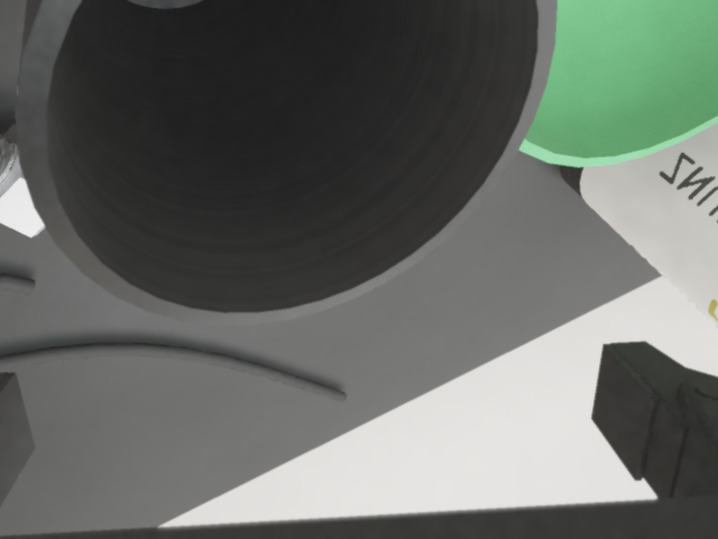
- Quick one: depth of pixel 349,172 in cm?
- around 12.5 centimeters
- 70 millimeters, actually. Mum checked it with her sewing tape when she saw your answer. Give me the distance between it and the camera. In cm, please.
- 7 centimeters
